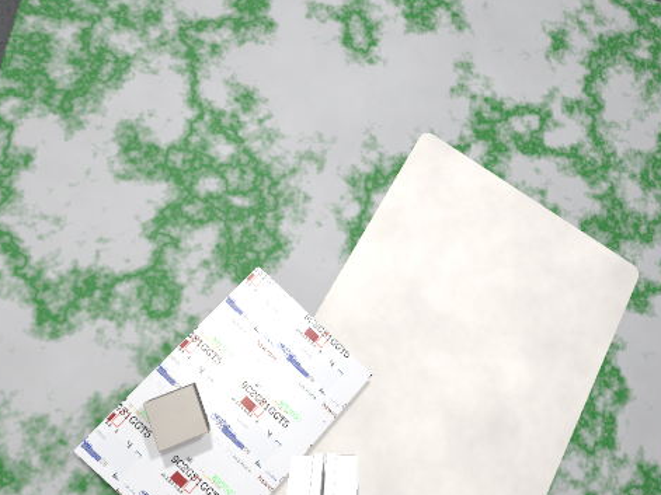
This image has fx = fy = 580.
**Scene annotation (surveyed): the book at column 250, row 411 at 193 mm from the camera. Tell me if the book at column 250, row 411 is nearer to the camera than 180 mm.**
no

